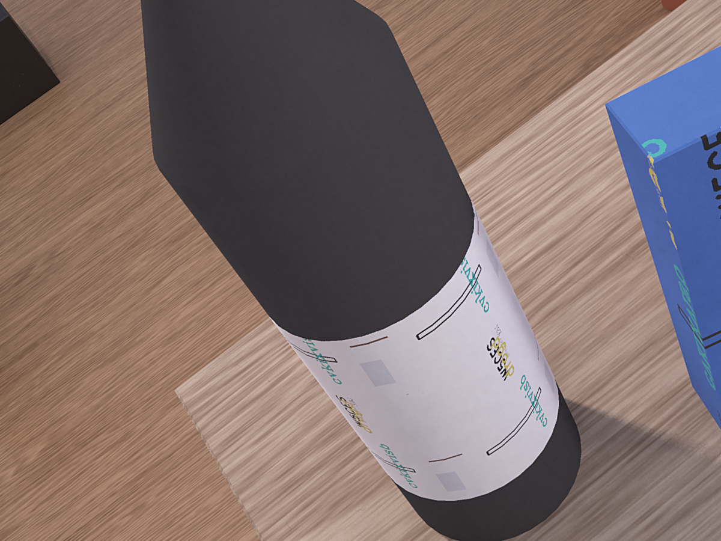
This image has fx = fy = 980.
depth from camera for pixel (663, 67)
608mm
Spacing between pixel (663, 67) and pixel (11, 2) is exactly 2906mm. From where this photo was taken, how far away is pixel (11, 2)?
3106mm
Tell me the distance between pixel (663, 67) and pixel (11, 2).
2906mm
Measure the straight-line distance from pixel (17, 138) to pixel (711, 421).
2283mm
